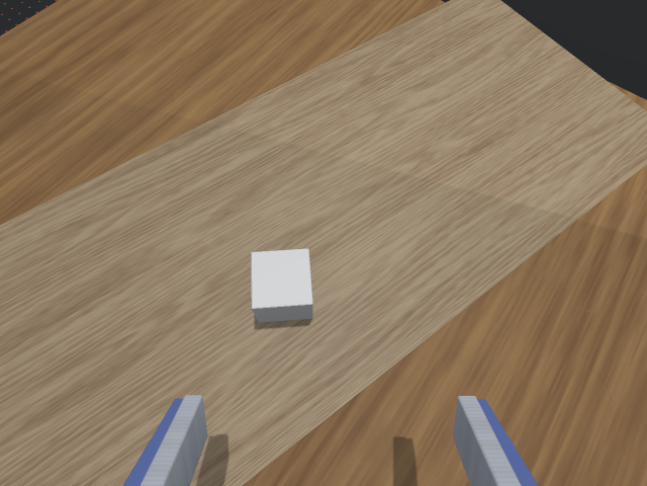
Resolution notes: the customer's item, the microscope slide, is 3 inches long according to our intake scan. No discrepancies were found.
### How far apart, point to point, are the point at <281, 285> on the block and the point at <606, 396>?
7.3 inches

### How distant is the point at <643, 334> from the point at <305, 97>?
10.3 inches

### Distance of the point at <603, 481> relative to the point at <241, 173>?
10.3 inches

